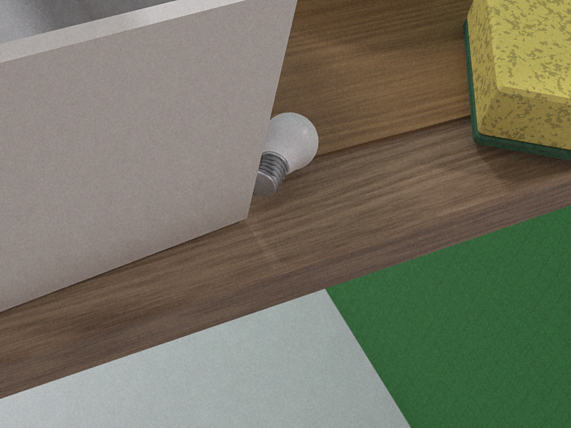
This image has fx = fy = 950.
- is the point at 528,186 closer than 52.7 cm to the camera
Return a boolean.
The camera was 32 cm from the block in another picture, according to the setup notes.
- True
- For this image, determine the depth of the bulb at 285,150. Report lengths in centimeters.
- 39.9 cm
